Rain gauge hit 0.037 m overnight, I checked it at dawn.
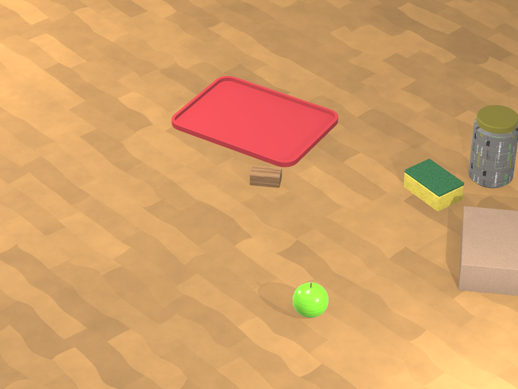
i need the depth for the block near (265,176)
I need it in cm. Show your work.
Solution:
Physical size ~ 3.8 cm
Endpoints: (264, 186), (266, 166)
Apparent size = sqrt((266 - 264)**2 + (186 - 166)**2) = 20 px
Focal length ~ 1480 px
Distance = focal length * physical size / apparent size = 1480 * 3.8 / 20 = 281.2 cm
